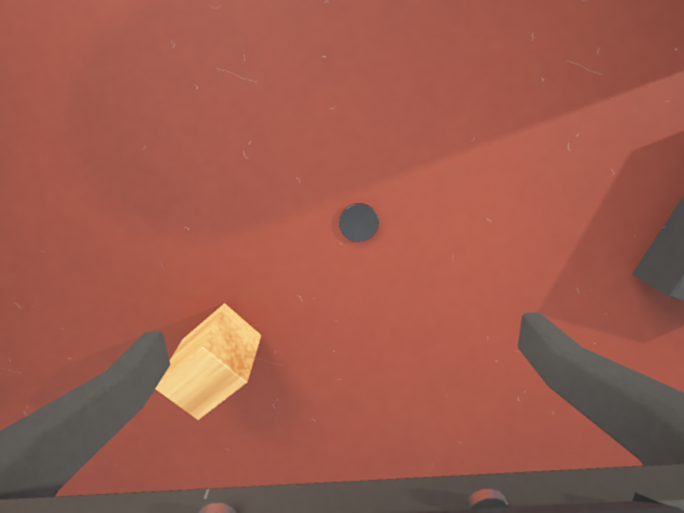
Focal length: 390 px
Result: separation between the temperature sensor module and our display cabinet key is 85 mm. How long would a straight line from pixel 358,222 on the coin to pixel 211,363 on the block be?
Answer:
Roughly 95 mm in a straight line.
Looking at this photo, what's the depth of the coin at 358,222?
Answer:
Depth: 191 mm.
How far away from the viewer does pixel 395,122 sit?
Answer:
Pixel 395,122 sits about 176 mm away.
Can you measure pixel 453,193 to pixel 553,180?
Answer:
That's roughly 48 mm.
